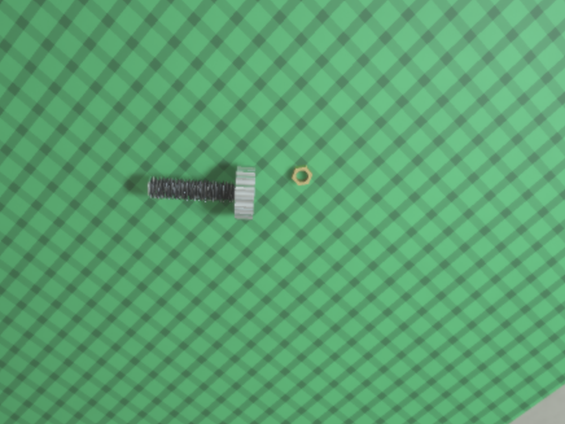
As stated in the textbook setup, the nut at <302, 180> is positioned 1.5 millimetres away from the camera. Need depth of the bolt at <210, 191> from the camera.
Roughly 293 millimetres

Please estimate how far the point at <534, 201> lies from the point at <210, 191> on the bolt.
Roughly 181 millimetres

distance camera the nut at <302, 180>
That 1.5 millimetres doesn't fit this picture. I'd estimate 308 millimetres.

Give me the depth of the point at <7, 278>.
Roughly 328 millimetres

